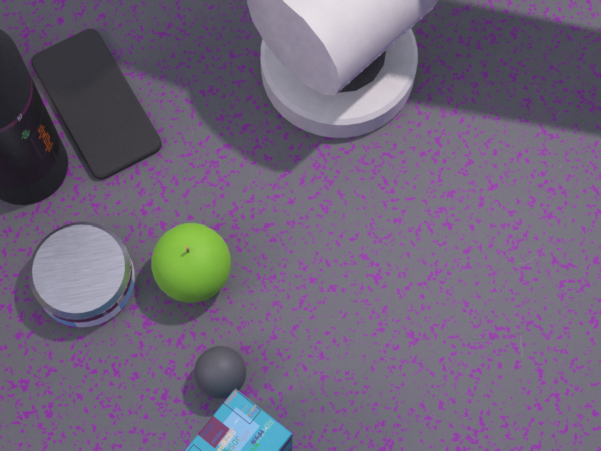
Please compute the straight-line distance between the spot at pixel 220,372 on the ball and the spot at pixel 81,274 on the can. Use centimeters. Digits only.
14.4
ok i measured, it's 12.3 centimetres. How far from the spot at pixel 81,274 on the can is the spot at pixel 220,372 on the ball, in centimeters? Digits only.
12.3
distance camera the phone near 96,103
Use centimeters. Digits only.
85.2
